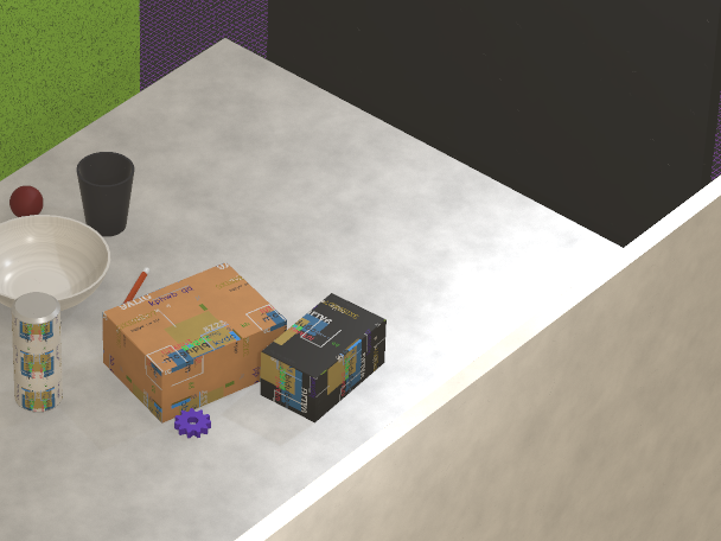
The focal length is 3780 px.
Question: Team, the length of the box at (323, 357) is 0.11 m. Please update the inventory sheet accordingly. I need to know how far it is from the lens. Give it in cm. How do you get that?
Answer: Physical size ≈ 11.0 cm (from the question)
Edges: (273, 400), (373, 313)
Size in pixels = √((373 − 273)² + (400 − 313)²) = 133 px
Depth = focal length × physical size ÷ size in pixels = 3780 × 11.0 ÷ 133 = 312.6 cm
